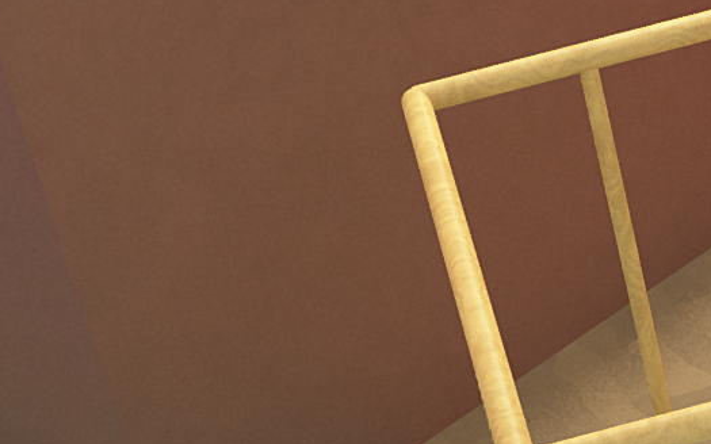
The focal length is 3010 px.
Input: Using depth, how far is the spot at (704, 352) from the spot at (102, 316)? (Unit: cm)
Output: approximately 21.2 centimetres
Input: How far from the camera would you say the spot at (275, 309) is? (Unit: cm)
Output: approximately 91 centimetres
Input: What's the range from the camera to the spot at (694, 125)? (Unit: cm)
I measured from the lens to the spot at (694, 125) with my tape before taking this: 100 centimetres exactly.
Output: 100 centimetres
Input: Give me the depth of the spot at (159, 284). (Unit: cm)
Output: approximately 87.7 centimetres
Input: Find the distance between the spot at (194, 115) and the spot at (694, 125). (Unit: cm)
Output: approximately 20.7 centimetres
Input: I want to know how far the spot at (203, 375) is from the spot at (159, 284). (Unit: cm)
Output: approximately 3.6 centimetres
